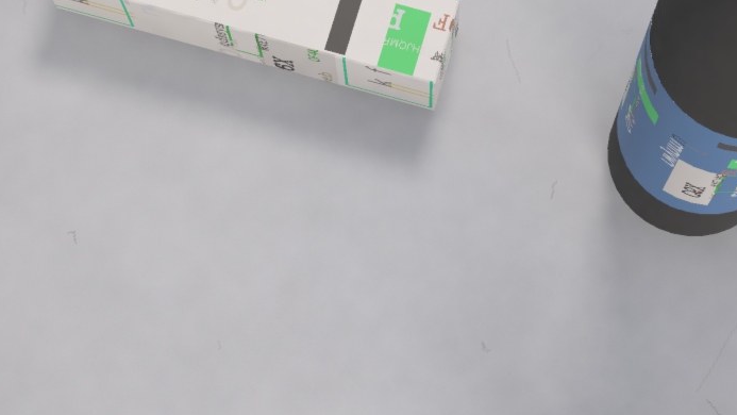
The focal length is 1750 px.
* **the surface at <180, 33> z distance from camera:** 793 mm.
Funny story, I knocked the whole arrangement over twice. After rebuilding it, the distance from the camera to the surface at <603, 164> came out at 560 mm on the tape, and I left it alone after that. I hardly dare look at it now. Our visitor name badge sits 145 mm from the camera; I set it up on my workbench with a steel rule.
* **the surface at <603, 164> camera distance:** 560 mm.
